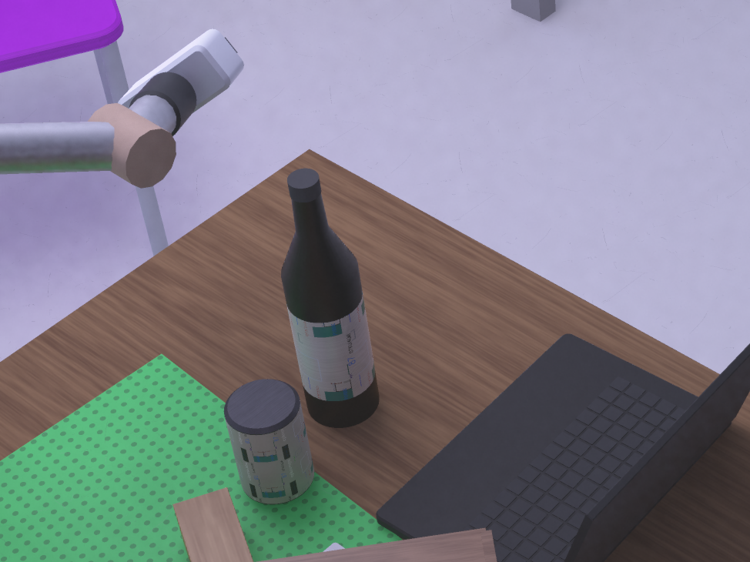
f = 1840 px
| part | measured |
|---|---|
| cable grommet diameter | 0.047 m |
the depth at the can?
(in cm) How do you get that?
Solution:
Real size ≈ 12.5 cm
Edges: (256, 381), (282, 503)
Apparent size = √((282 - 256)² + (503 - 381)²) = 125 px
Distance from the camera = focal length · real size / apparent size = 1840 · 12.5 / 125 = 184.0 cm
